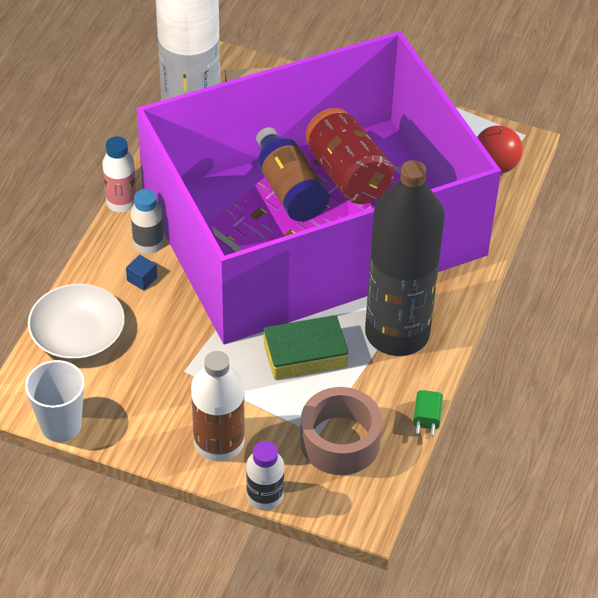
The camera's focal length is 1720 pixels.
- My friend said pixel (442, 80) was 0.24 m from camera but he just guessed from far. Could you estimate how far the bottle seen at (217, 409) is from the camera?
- 2.09 m
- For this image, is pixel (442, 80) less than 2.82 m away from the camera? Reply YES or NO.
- NO
